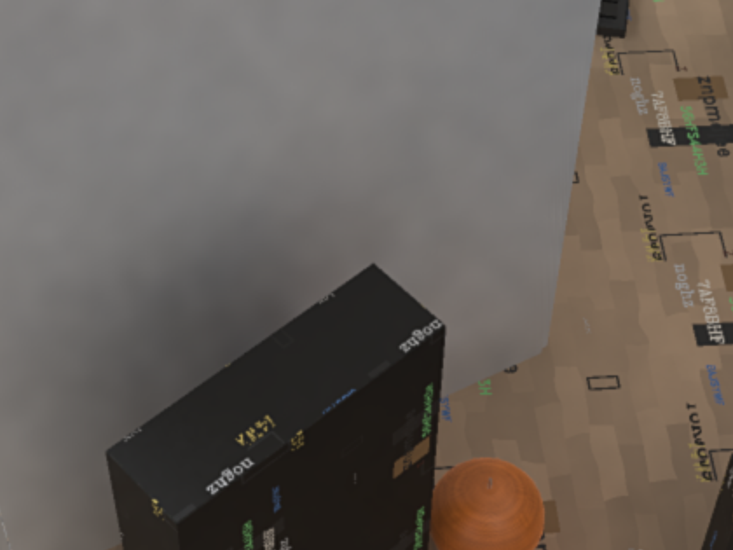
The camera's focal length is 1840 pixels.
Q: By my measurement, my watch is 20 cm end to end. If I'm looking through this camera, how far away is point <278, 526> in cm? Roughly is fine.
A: 101 cm
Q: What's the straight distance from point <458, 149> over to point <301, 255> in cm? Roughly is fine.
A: 12 cm
